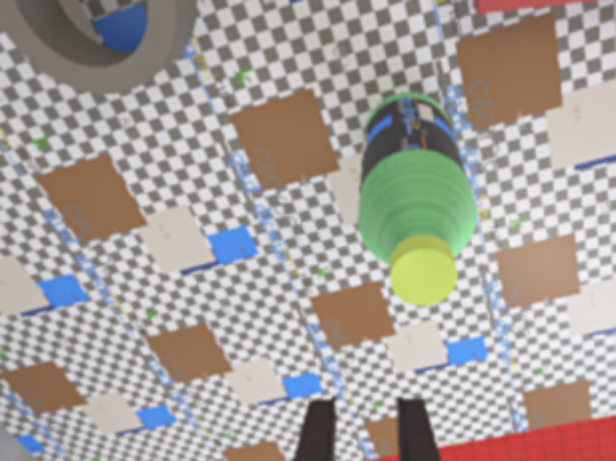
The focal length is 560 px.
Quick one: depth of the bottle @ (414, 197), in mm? 270 mm
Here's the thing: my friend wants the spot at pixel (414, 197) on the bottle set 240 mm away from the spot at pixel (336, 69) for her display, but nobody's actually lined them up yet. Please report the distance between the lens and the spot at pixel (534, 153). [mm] 408 mm
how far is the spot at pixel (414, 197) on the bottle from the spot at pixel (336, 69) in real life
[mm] 163 mm
